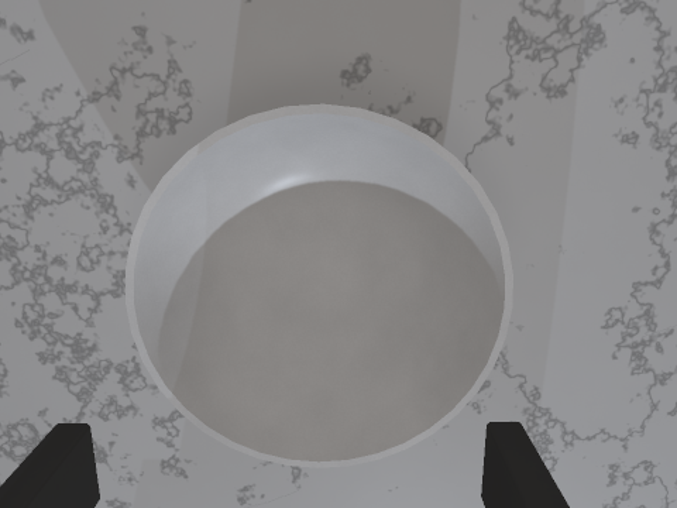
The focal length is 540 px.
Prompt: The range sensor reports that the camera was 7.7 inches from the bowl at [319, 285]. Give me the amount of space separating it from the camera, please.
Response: 7.7 inches.

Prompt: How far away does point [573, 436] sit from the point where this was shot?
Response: It's 8.6 inches away.

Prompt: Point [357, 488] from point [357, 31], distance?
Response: Straight line: 7 inches.

